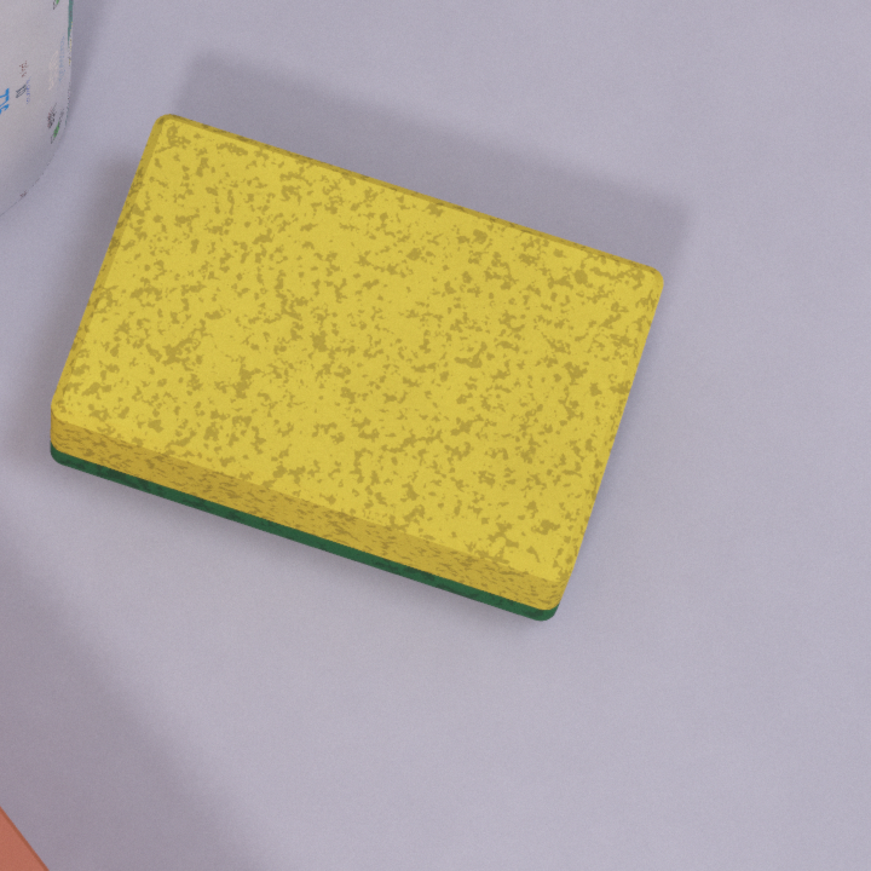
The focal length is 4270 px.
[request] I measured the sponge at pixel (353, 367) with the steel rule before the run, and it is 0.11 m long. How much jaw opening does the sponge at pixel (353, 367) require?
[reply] 0.076 m.
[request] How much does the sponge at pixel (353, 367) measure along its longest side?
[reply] 0.11 m.
